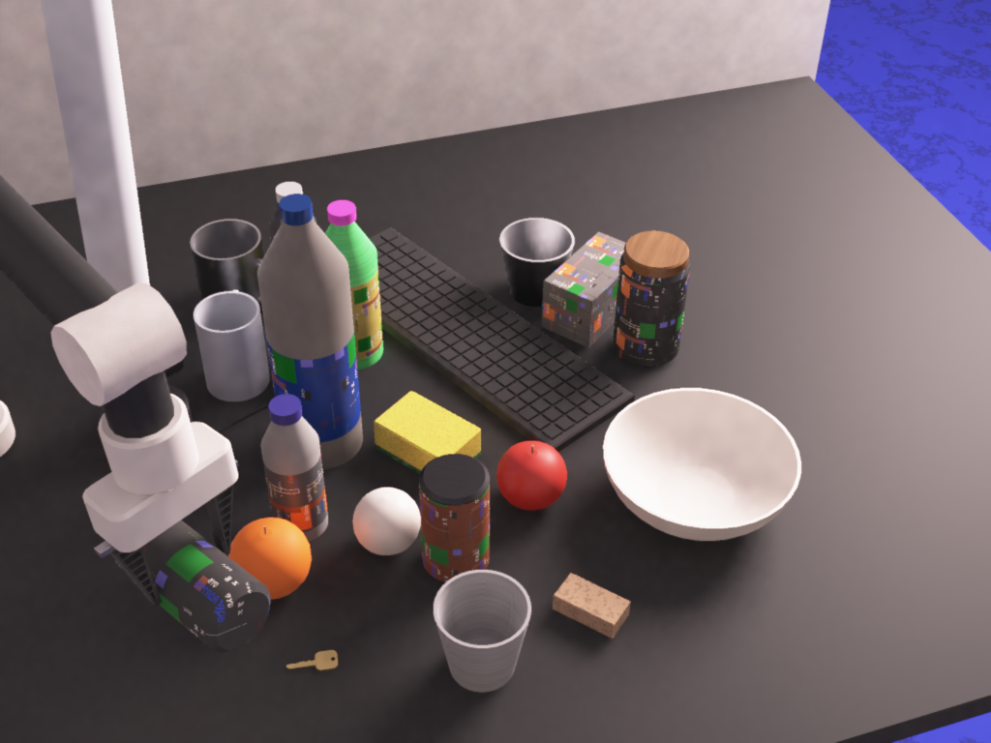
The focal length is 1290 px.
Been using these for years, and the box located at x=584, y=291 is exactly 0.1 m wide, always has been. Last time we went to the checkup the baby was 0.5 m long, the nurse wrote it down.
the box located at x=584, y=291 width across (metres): 0.1
